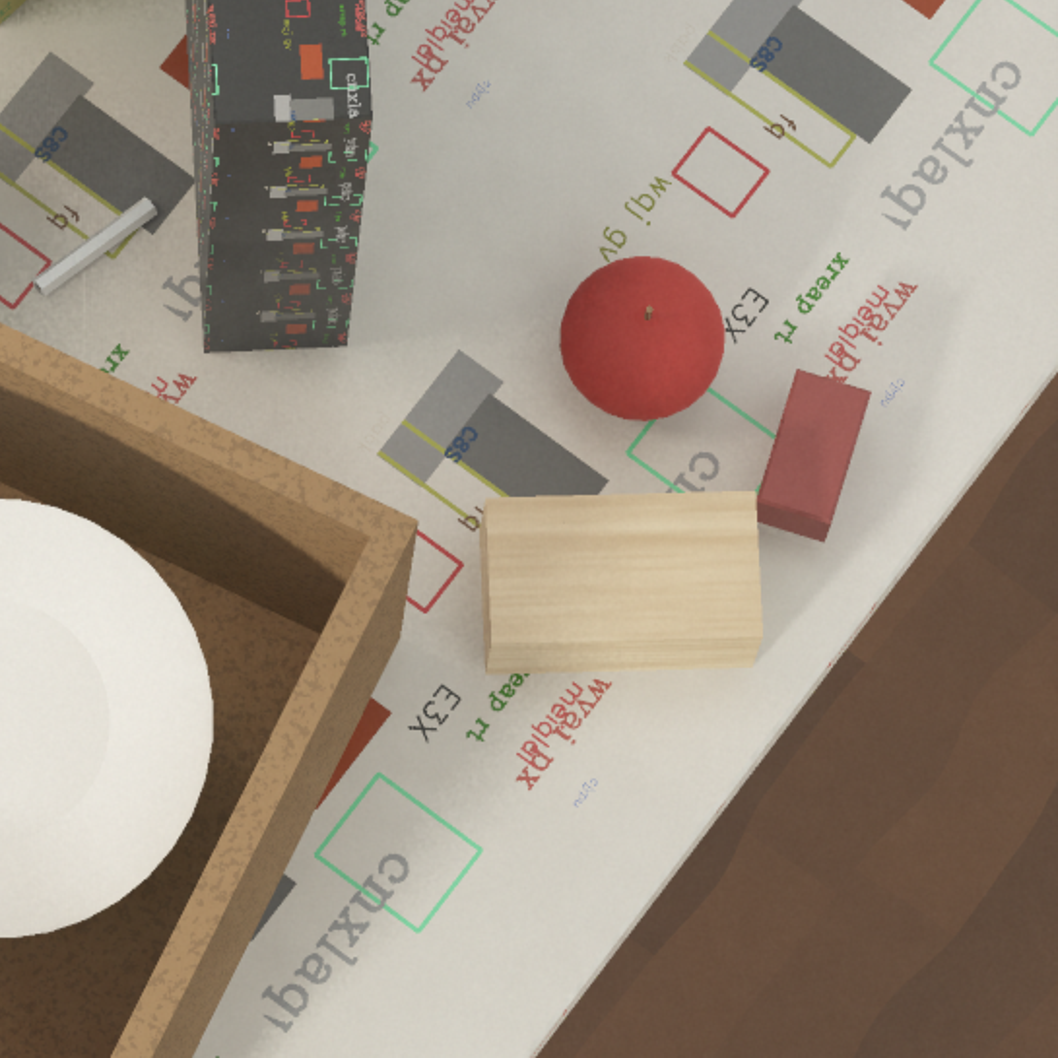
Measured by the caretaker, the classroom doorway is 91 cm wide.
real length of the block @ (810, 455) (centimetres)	6
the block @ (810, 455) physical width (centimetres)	3
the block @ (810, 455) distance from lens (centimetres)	281
